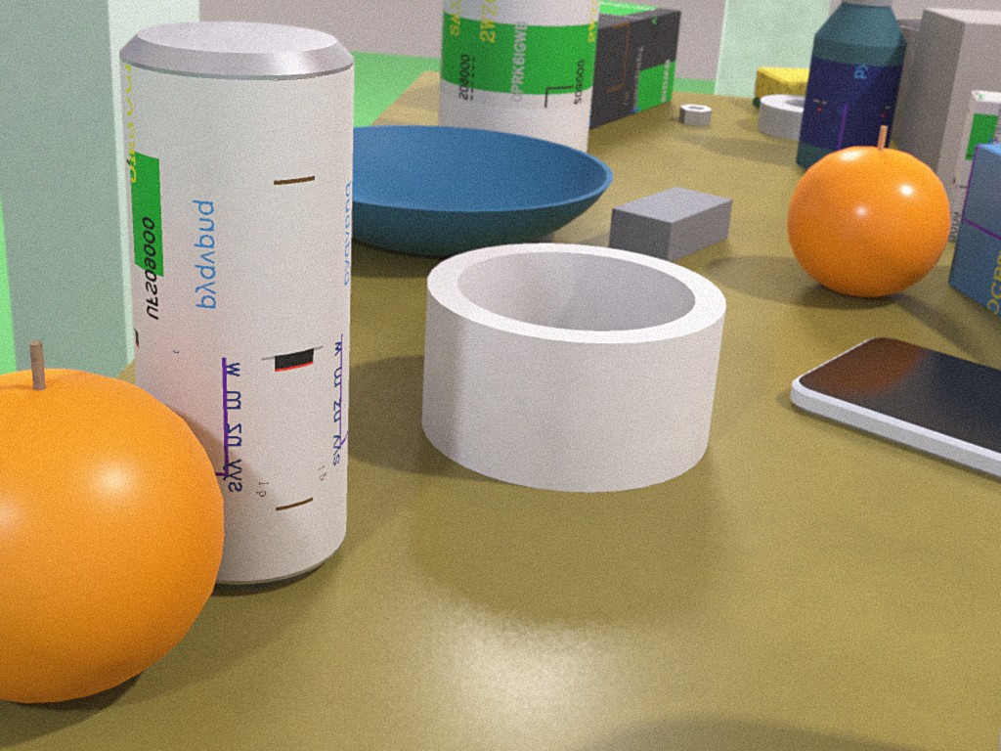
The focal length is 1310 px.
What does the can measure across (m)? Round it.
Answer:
0.05 m
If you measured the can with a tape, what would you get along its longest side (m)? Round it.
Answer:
0.14 m
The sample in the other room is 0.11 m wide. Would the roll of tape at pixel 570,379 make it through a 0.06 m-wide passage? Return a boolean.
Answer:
false
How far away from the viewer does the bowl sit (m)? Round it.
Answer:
0.68 m
